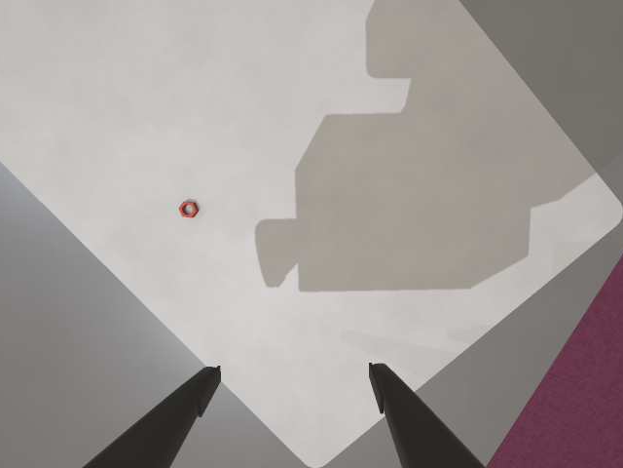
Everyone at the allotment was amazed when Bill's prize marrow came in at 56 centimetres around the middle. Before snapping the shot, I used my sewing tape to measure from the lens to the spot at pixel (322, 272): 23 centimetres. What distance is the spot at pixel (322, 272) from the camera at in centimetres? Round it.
23 centimetres.
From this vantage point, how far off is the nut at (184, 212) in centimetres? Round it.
22 centimetres.
